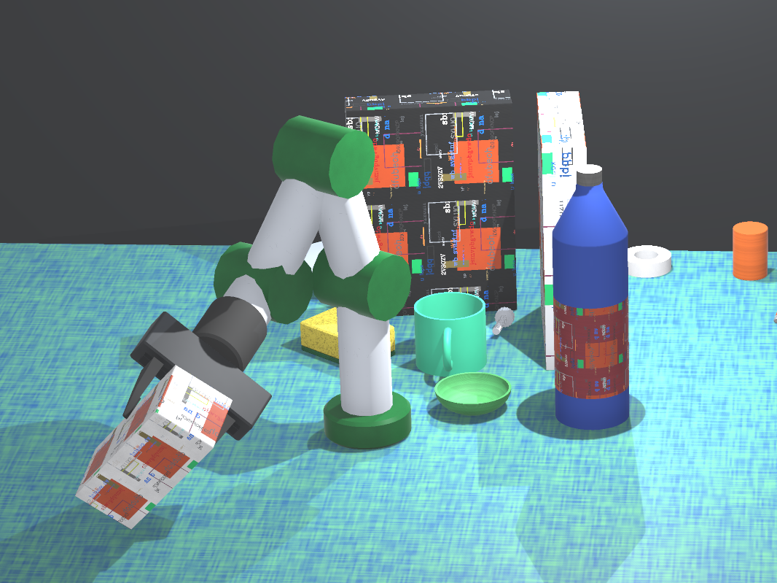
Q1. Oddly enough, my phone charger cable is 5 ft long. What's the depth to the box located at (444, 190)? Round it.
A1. Roughly 13 ft.

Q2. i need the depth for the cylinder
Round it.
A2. 13 ft.

